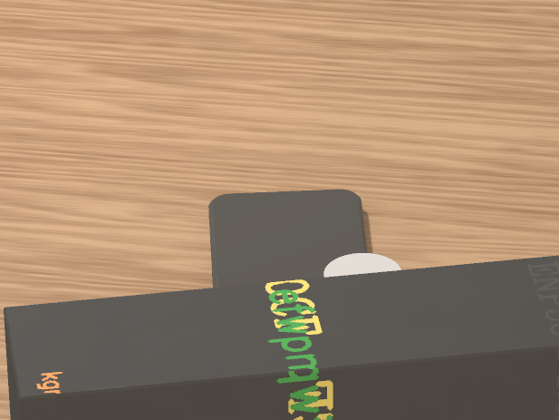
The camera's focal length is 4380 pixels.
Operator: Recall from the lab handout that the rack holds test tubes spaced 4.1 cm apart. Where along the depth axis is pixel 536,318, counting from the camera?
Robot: ~149 cm
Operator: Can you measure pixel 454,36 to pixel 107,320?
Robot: ~63 cm
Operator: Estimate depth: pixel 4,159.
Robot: ~201 cm
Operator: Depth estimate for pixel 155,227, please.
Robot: ~195 cm
